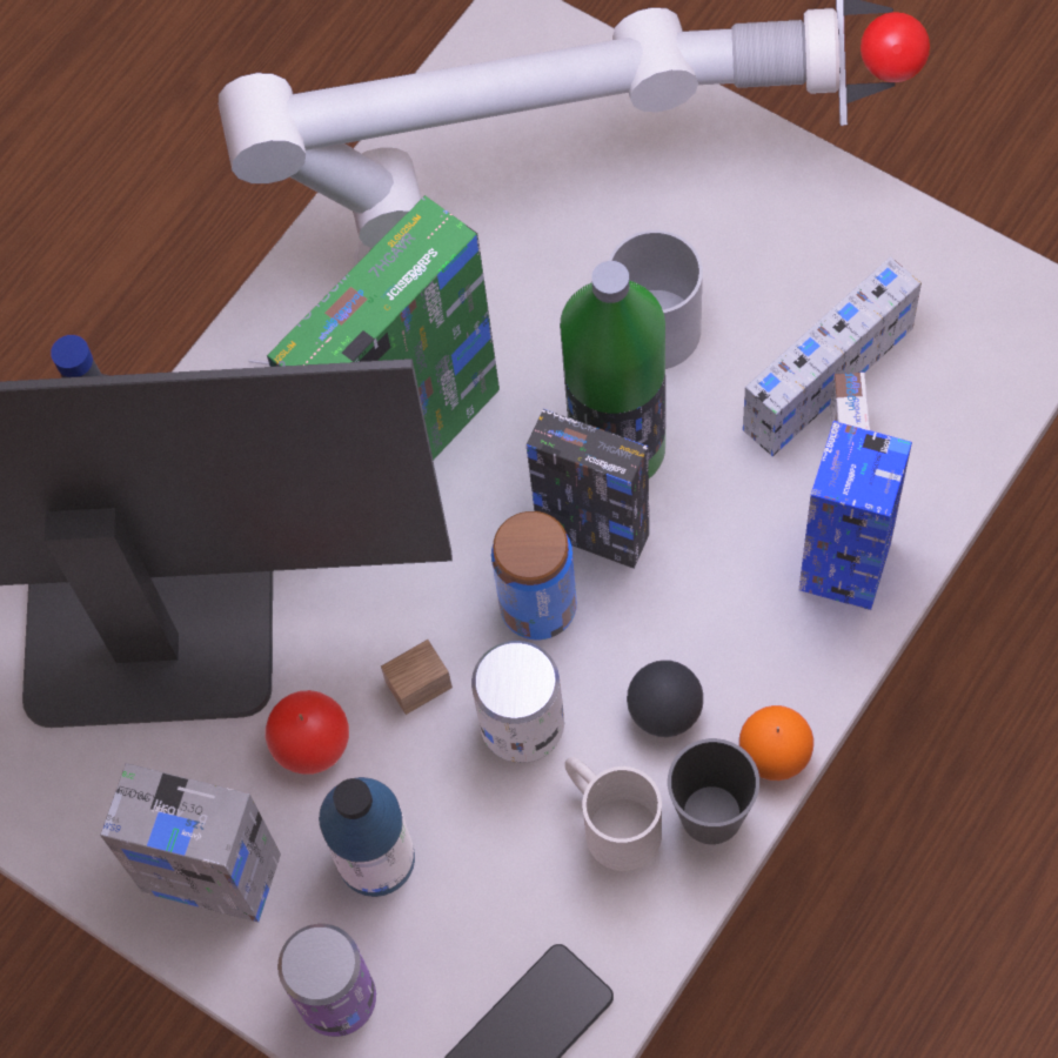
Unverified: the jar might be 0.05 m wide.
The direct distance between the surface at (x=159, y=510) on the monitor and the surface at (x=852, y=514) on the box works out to 0.56 m.
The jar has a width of 0.07 m.
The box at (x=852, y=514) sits 1.99 m from the camera.
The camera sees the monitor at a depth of 1.92 m.
